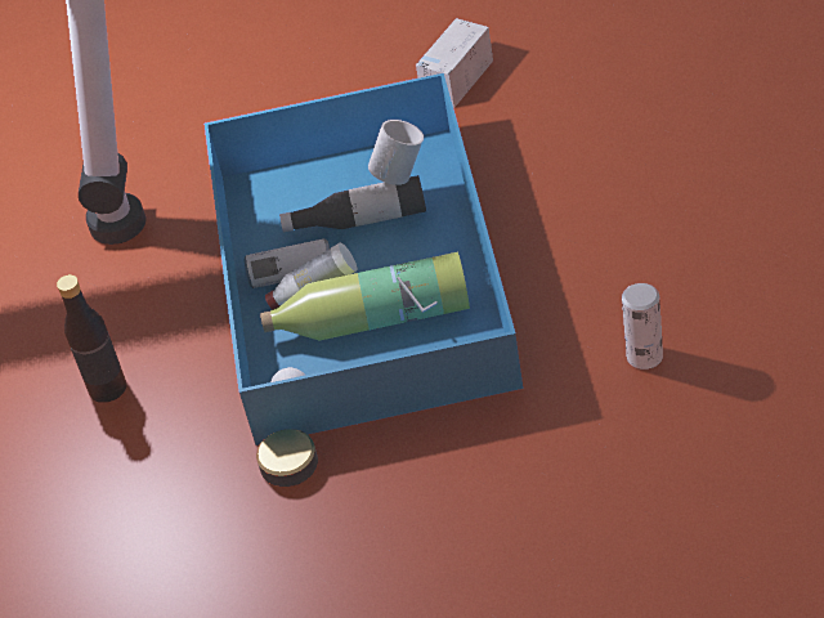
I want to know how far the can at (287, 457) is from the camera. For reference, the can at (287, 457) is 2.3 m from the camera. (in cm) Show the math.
Distance from the camera ~ 230.0 cm (given)
No estimate is needed, so the answer is 230.0 cm.
